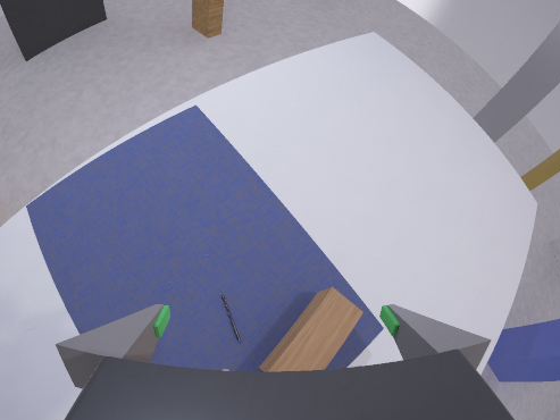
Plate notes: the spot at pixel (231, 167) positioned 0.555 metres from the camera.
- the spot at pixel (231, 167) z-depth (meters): 0.555
